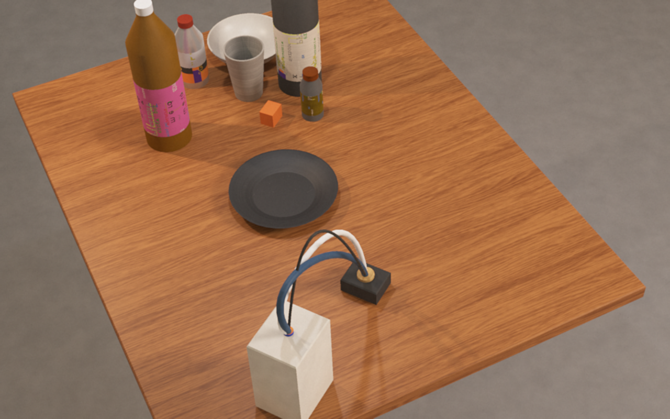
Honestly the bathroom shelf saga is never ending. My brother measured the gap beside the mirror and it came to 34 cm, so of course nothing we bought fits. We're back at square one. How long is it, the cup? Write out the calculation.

Distance from the camera ~ 206.3 cm
Opposite edges: (243, 35), (243, 101)
Apparent span = 101 - 35 = 66 px
Focal length ~ 1050 px
True span = distance from the camera * apparent span / focal length = 206.3 * 66 / 1050 = 13.0 cm
